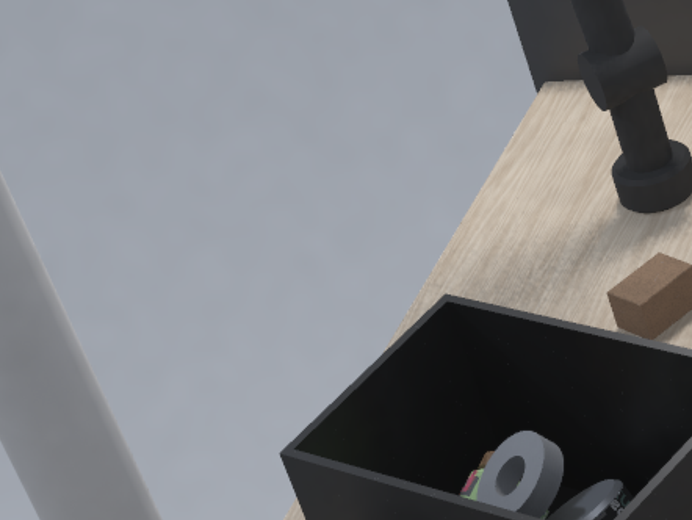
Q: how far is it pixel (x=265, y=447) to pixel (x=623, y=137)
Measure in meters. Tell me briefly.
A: A straight line from pixel (x=265, y=447) to pixel (x=623, y=137) would be 1.65 m long.
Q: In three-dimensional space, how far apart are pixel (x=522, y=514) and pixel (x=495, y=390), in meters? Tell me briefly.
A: In the real scene, pixel (x=522, y=514) and pixel (x=495, y=390) are separated by 0.28 m, point to point.
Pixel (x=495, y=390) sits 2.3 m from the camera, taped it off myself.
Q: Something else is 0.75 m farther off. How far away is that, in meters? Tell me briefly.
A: That comes to 3.05 m.
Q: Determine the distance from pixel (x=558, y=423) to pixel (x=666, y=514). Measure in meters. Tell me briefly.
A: The distance from pixel (x=558, y=423) to pixel (x=666, y=514) is 0.25 m.
